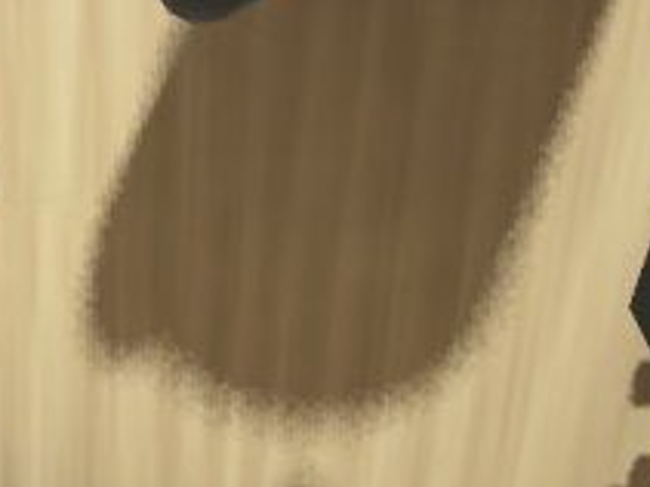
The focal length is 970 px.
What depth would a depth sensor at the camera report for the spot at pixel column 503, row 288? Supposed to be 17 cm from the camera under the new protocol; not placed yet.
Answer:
approx. 19.7 cm
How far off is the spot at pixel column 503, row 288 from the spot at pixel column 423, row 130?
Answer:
approx. 3.6 cm
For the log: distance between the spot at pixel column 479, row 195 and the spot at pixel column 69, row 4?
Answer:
approx. 8.5 cm
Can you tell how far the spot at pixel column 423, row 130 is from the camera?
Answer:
approx. 18.2 cm
